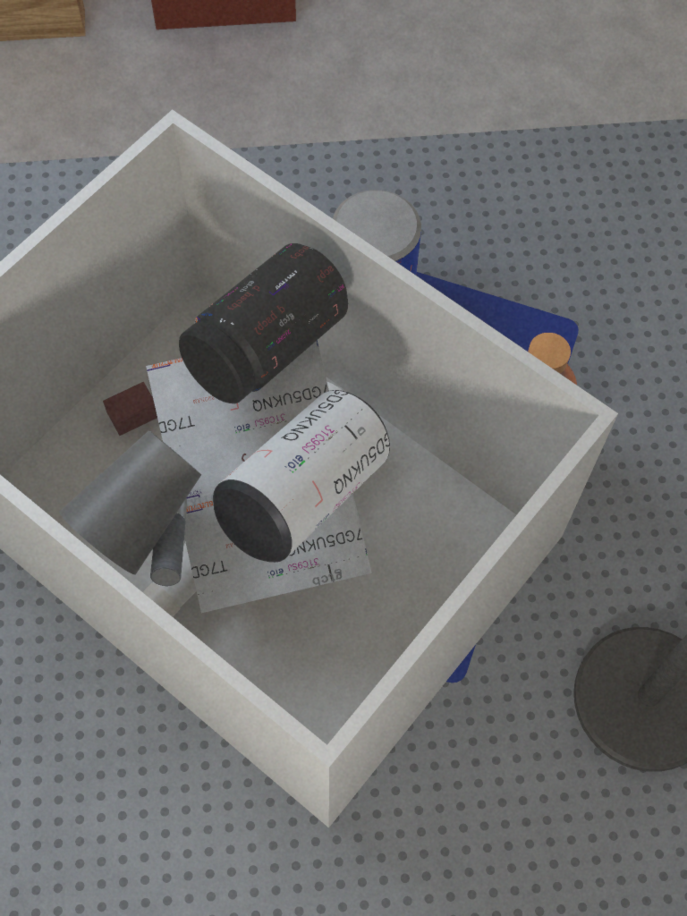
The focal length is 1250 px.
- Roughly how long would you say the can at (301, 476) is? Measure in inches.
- 5.2 inches
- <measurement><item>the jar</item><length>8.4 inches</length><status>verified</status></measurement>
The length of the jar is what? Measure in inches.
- 8.4 inches
